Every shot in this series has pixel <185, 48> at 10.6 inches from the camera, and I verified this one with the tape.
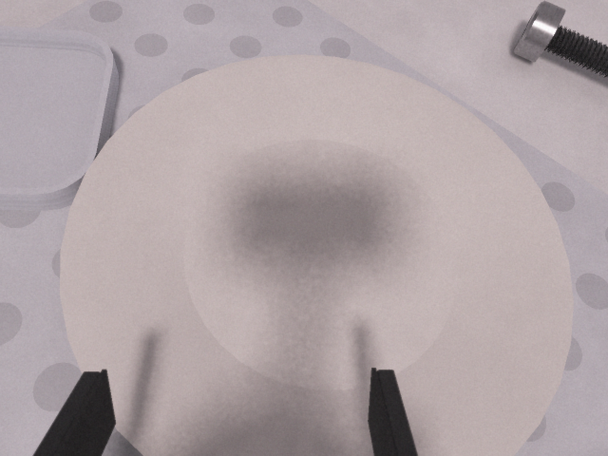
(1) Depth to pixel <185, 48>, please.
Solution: The depth is 10.6 inches.
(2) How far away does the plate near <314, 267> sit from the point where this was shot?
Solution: 8.4 inches from the camera.
